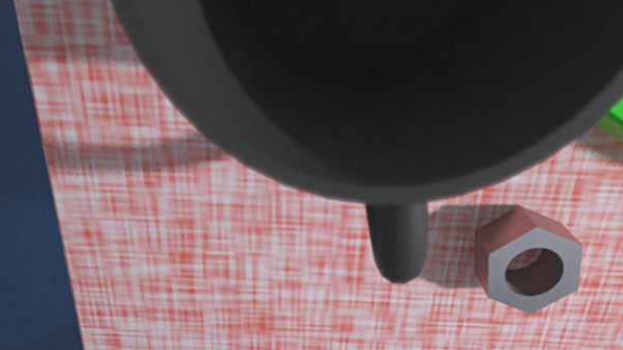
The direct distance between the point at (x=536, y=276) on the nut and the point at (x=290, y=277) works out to 94 millimetres.
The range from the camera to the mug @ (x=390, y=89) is 128 millimetres.
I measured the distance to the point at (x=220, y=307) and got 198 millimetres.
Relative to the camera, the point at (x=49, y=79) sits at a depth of 162 millimetres.
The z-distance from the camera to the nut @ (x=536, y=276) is 180 millimetres.
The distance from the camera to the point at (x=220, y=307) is 198 millimetres.
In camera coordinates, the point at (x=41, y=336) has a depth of 1067 millimetres.
